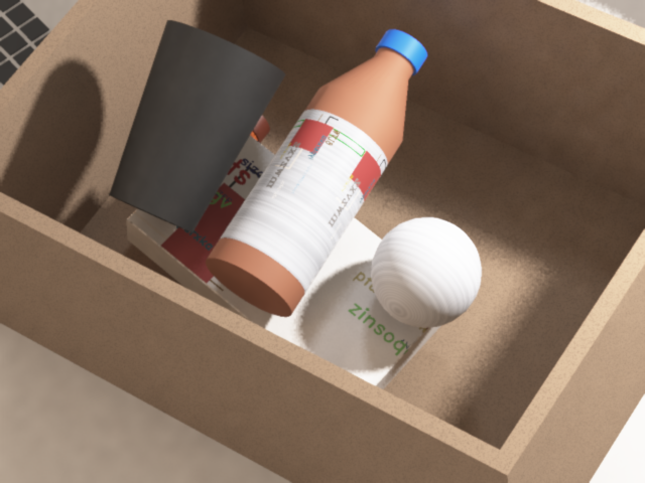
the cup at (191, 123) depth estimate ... 46.8 in
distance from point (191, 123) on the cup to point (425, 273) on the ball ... 6.5 in
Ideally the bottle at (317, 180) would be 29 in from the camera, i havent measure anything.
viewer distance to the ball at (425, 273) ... 46.3 in
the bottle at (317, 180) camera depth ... 46.9 in
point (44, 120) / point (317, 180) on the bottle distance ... 7.6 in
